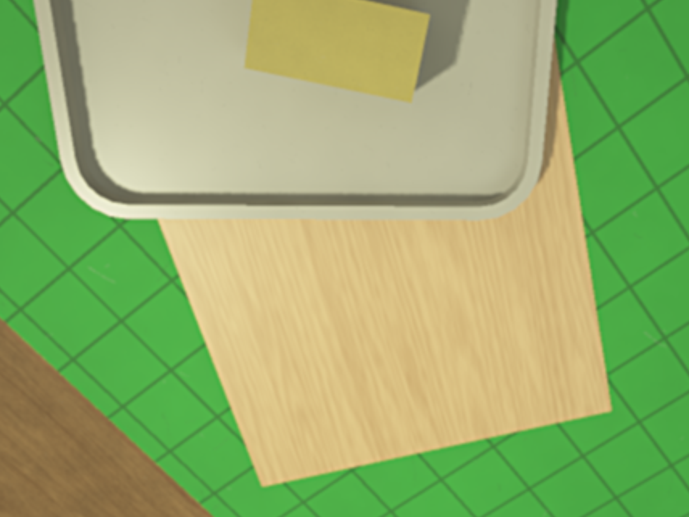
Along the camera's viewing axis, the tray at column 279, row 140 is 332 millimeters out.
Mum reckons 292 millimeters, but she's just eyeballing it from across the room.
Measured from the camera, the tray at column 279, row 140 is 332 millimeters away.
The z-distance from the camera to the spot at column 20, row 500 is 1489 millimeters.
